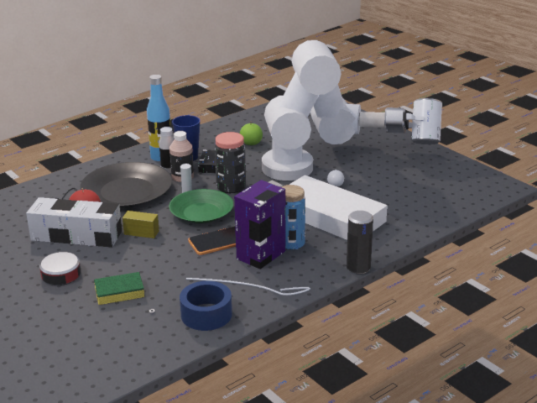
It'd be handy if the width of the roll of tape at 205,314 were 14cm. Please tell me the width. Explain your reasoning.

Depth ≈ 177.0 cm
Endpoints: (181, 306), (231, 304)
Size in the image = √((231 − 181)² + (306 − 304)²) = 50 px
Focal length ≈ 900 px
Physical size = depth × size in the image / focal length = 177.0 × 50 / 900 = 9.8 cm
